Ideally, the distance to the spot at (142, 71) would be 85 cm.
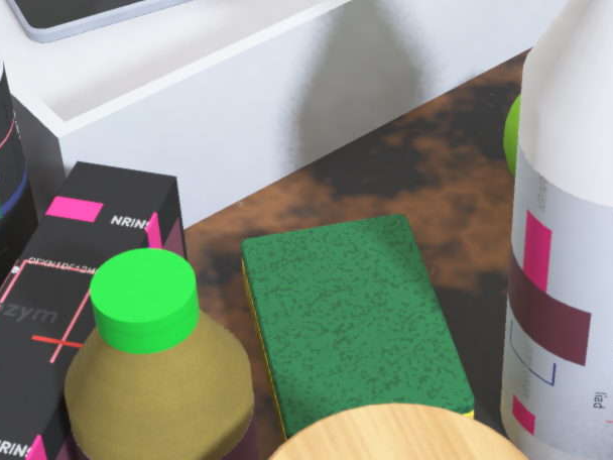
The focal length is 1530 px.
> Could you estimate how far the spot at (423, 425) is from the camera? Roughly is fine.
42 cm.
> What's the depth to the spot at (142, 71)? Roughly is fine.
73 cm.
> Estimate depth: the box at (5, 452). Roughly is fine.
45 cm.
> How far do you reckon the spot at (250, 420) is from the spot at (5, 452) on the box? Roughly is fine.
7 cm.
